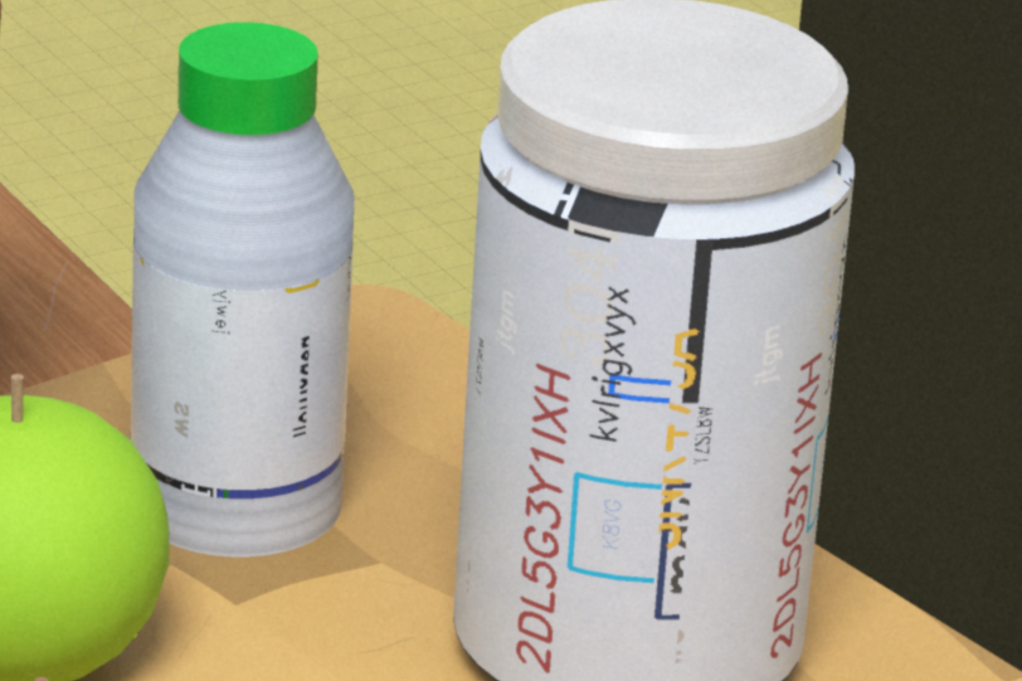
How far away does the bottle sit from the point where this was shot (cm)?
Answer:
87.9 cm
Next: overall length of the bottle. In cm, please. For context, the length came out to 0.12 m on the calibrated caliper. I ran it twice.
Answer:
12 cm
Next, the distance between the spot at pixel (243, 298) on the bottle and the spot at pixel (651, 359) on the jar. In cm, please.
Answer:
11.2 cm
